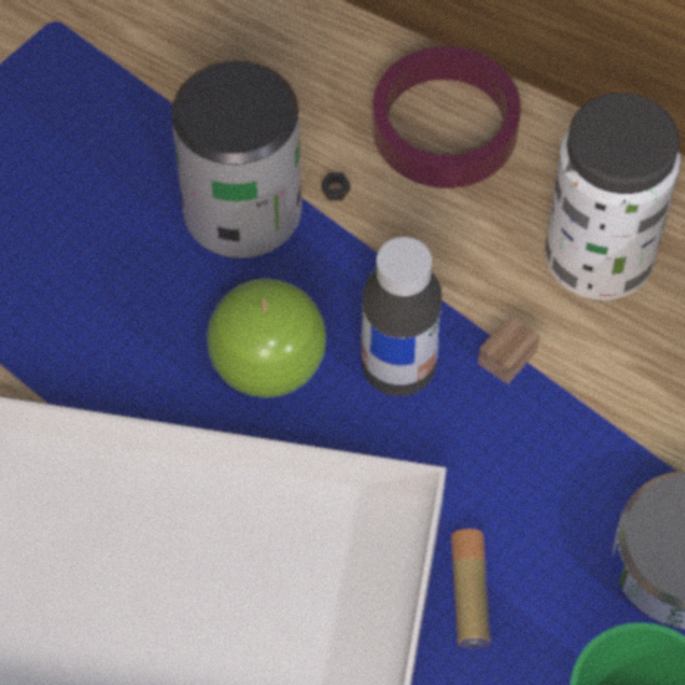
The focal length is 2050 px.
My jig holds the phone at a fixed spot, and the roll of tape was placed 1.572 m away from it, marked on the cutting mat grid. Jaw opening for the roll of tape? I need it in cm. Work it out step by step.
Depth ≈ 157.2 cm (from the question)
Edge pixels: (373, 117), (519, 117)
Apparent size = 519 - 373 = 146 px
Actual size = depth · apparent size / focal length = 157.2 · 146 / 2050 = 11.2 cm
